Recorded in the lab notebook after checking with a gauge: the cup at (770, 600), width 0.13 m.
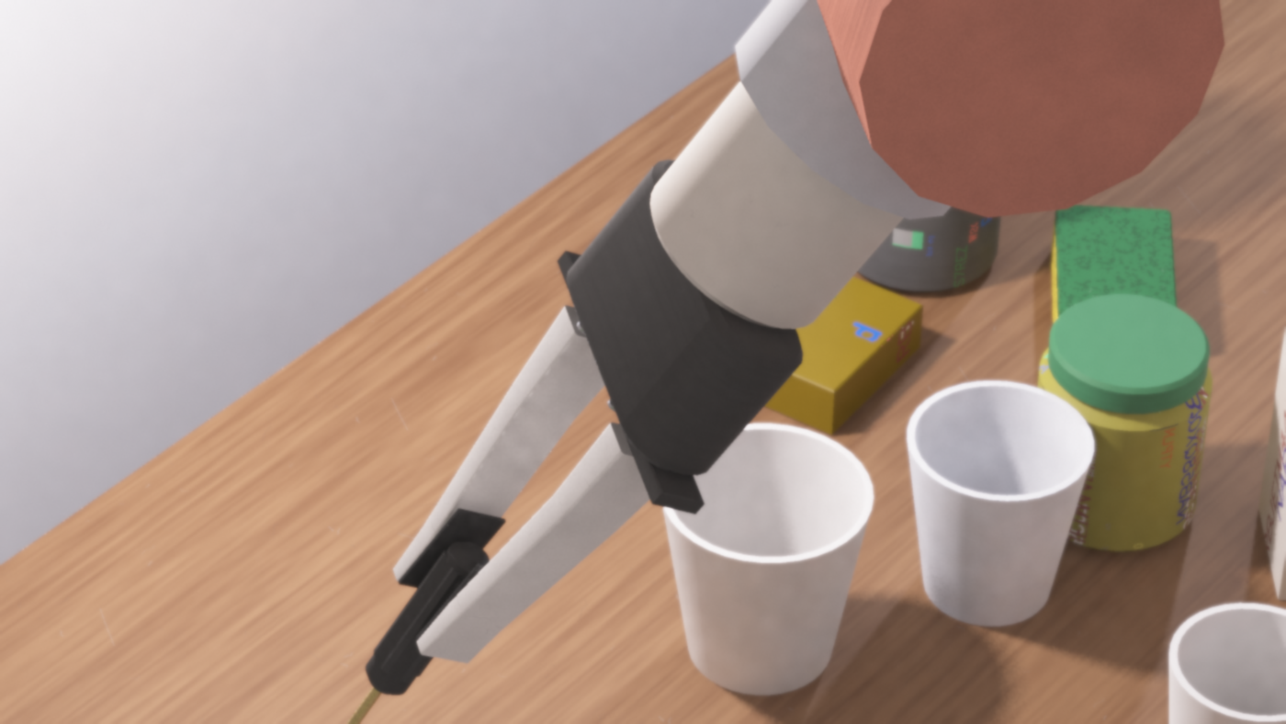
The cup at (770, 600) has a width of 0.13 m.
